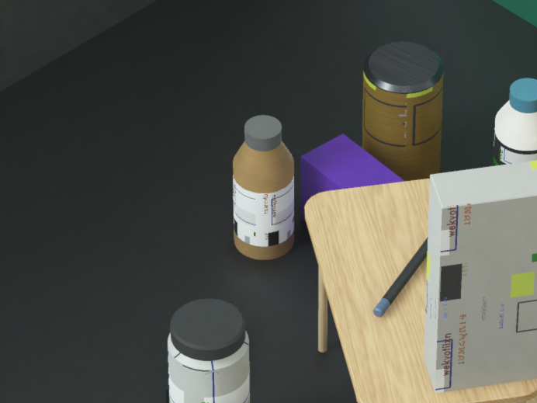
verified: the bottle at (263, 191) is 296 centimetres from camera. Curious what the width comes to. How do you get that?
Depth ≈ 296.0 cm (as stated)
Endpoints: (233, 187), (293, 187)
Apparent size = 293 − 233 = 60 px
Focal length ≈ 3520 px
True size = depth × apparent size ÷ focal length = 296.0 × 60 ÷ 3520 = 5.0 cm
